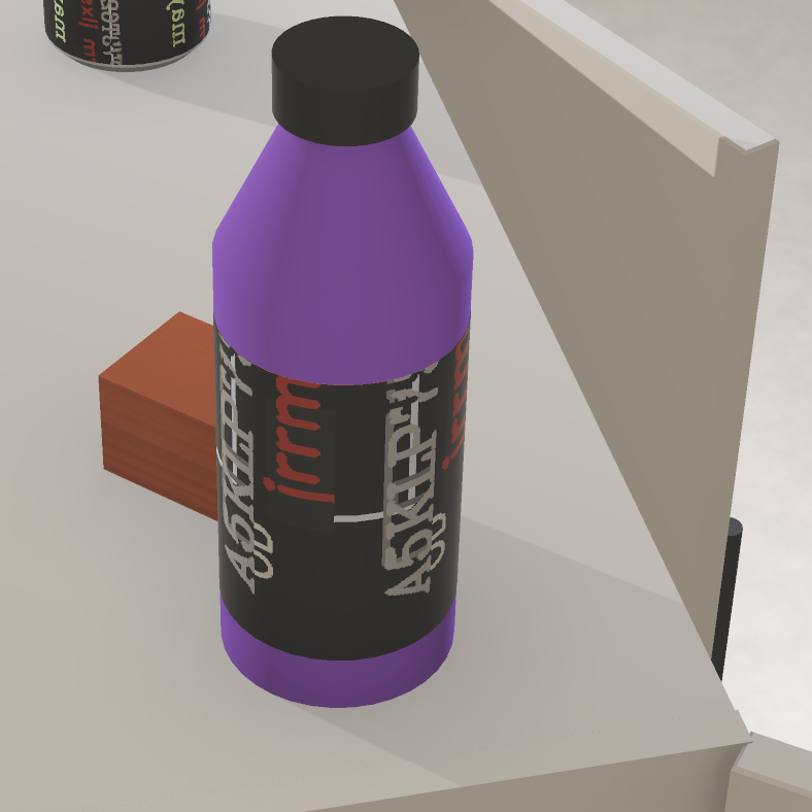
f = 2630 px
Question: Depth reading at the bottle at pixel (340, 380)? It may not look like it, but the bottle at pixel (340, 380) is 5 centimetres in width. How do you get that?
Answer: Physical size: about 5.0 cm, as given
Endpoints: (214, 361), (468, 361)
Size in pixels = 468 - 214 = 254 px
Distance = focal length * physical size / size in pixels = 2630 * 5.0 / 254 = 51.8 cm
